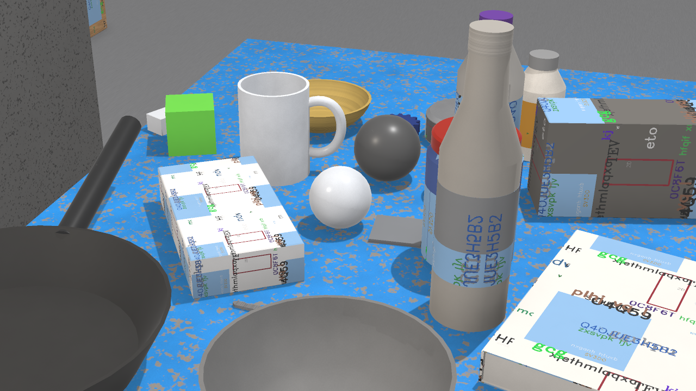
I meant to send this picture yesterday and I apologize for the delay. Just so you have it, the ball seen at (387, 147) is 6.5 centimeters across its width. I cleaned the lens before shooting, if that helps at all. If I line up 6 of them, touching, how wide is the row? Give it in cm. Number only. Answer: 39
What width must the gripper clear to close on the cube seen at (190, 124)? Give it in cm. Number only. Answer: 4.9
